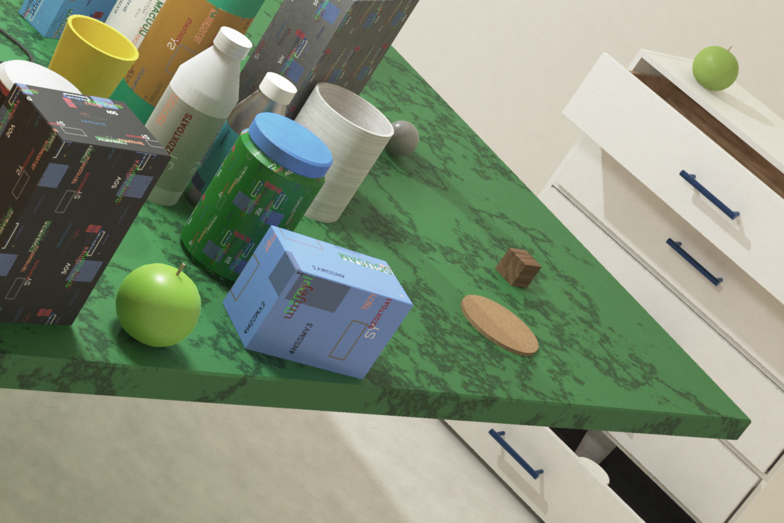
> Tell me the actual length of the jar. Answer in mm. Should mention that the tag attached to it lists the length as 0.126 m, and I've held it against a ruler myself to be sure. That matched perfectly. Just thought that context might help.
126mm end to end.
